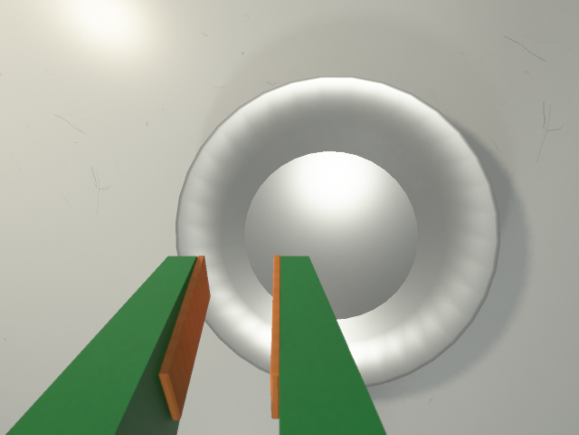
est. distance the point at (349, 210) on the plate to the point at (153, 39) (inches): 7.9
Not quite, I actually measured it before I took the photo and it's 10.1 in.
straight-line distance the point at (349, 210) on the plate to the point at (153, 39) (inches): 10.1
